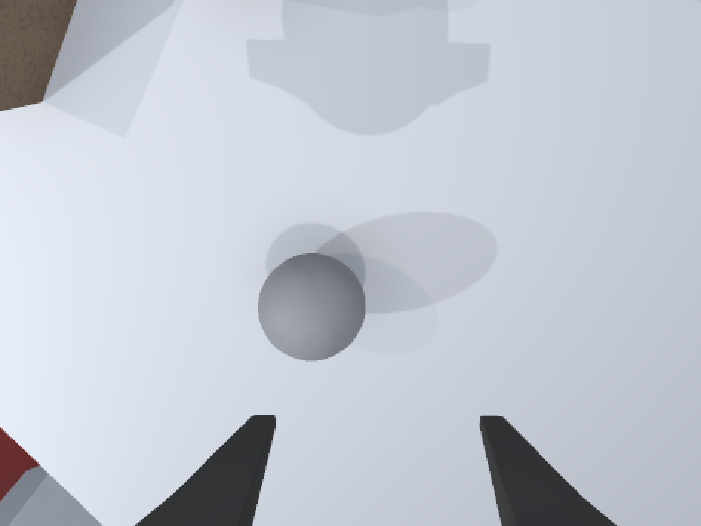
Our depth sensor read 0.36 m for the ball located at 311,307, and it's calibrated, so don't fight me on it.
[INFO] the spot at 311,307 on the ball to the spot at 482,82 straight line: 0.208 m
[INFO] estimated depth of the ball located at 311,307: 0.36 m
